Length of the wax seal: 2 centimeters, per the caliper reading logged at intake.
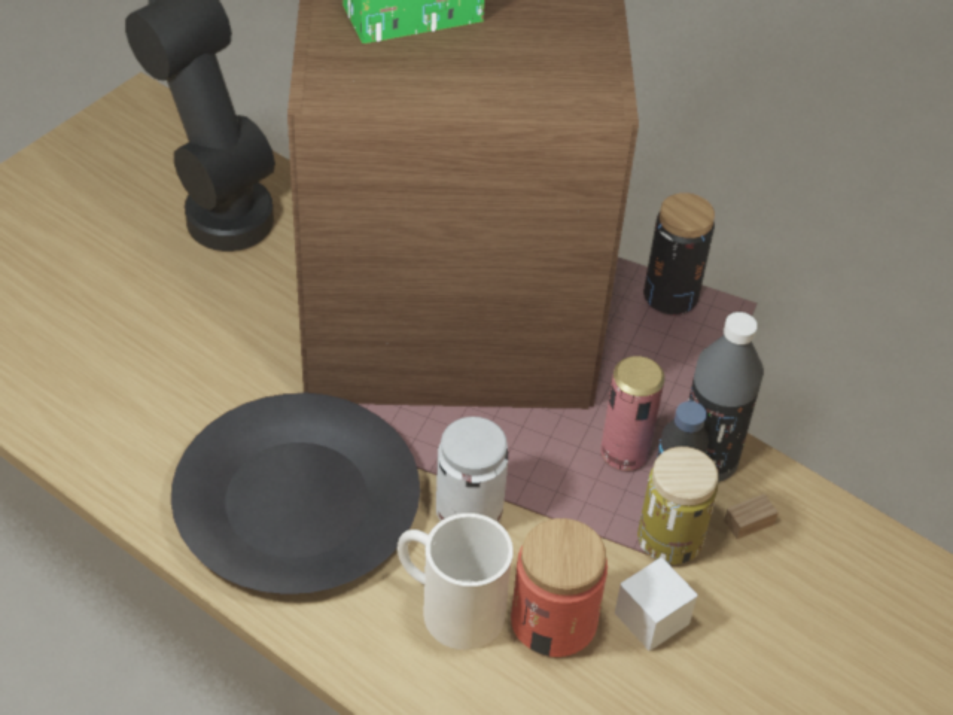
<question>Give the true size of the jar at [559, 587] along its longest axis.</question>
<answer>~14 centimeters</answer>
